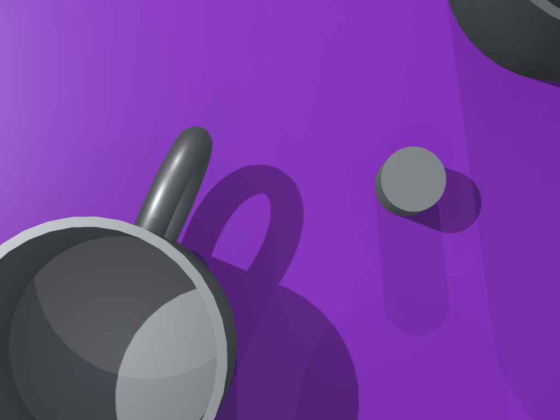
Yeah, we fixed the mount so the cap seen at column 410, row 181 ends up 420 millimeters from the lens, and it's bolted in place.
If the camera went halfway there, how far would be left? 210 millimeters.
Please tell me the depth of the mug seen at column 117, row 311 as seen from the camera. 442 millimeters.
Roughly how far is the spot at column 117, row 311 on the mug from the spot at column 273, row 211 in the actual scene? 65 millimeters.
